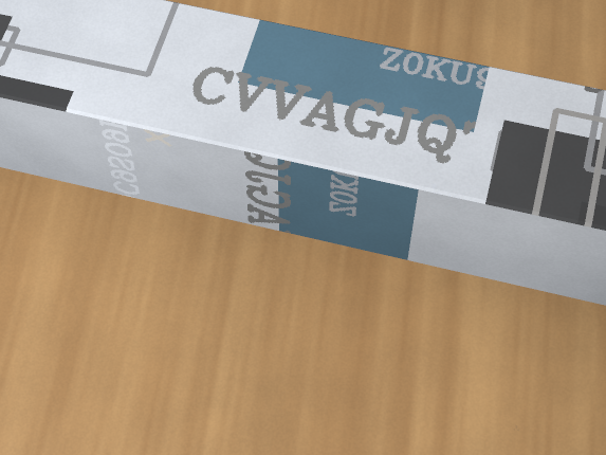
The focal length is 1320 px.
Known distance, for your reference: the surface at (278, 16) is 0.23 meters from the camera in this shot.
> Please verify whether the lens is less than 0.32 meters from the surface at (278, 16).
Yes
